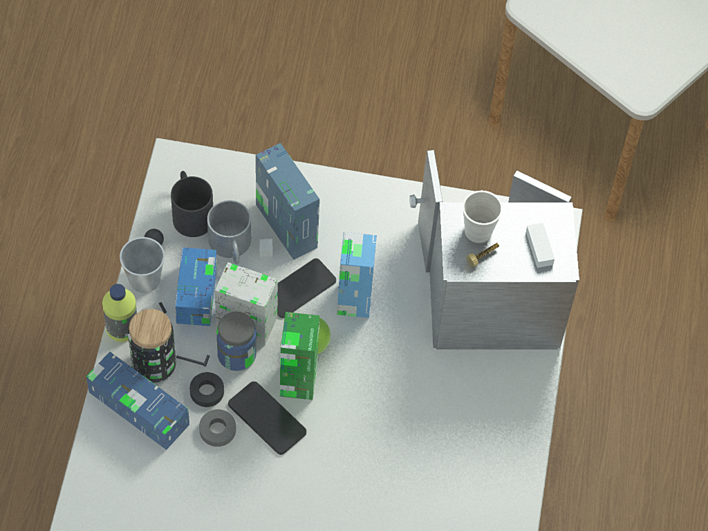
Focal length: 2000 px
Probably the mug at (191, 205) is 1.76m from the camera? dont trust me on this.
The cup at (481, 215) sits 3.74m from the camera.
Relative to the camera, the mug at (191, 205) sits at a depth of 4.05m.
